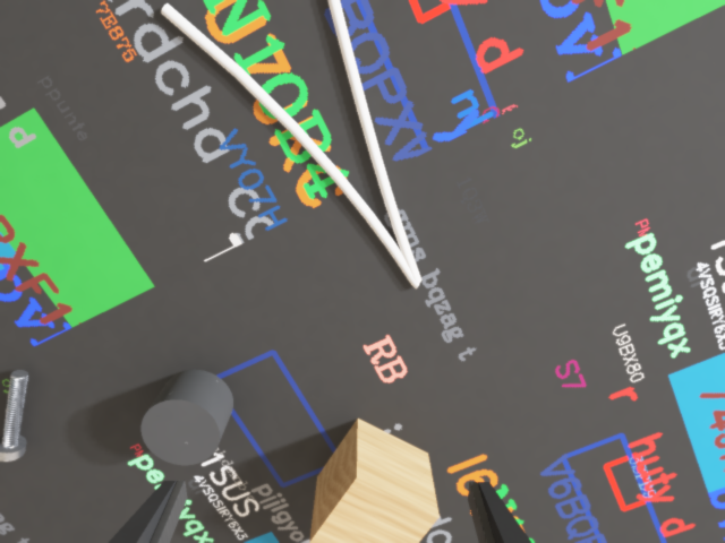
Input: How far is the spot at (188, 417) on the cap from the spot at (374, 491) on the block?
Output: 0.1 metres.
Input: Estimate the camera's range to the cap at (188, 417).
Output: 0.25 metres.
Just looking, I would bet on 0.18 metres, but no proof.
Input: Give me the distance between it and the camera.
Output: 0.25 metres.
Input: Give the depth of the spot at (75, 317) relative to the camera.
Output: 0.27 metres.
